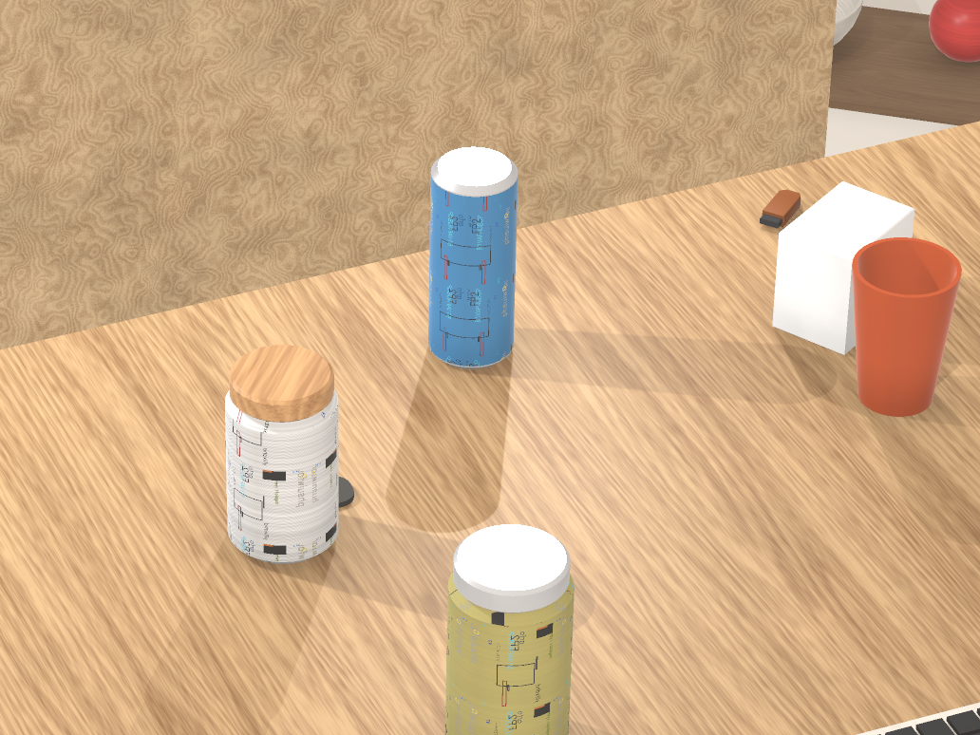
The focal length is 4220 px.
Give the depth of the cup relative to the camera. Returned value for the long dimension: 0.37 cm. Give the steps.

0.37 cm can't be right, so I'll go by the picture.
Real size ≈ 10.9 cm
Edge pixels: (906, 237), (906, 415)
Apparent size = 415 - 237 = 178 px
Depth = focal length * real size / apparent size = 4220 * 10.9 / 178 = 258.4 cm
